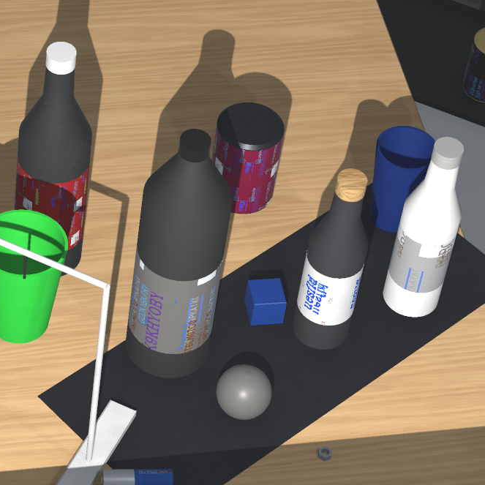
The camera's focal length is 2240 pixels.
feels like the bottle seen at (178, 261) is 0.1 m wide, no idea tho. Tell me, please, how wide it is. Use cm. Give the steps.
Distance from the camera ≈ 223.5 cm
Endpoints: (136, 246), (222, 260)
Apparent size = √((222 - 136)² + (260 - 246)²) = 87 px
Real size = distance from the camera · apparent size / focal length = 223.5 · 87 / 2240 = 8.7 cm
